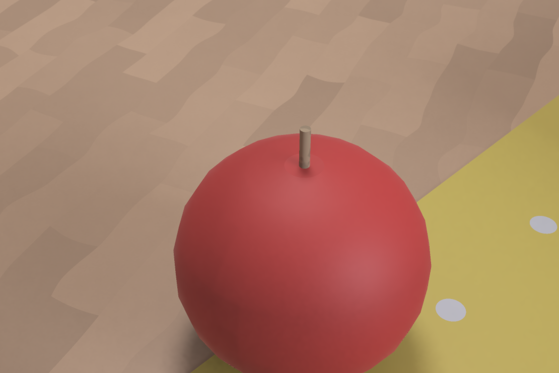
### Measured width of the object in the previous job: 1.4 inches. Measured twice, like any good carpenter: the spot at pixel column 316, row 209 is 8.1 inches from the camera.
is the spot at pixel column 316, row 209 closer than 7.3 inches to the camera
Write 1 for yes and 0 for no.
0

